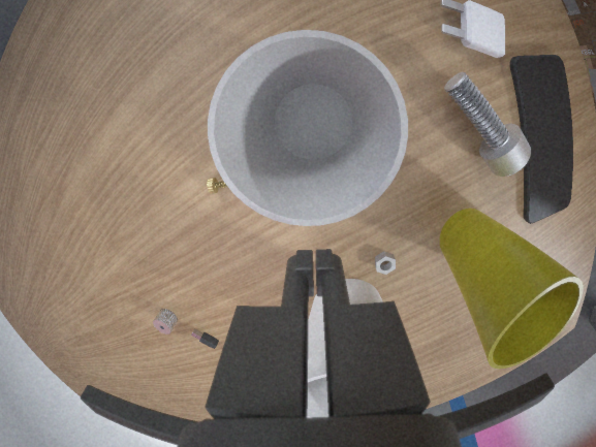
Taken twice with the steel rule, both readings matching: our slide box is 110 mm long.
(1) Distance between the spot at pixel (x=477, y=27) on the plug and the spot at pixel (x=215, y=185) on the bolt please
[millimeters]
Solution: Approximately 224 mm.
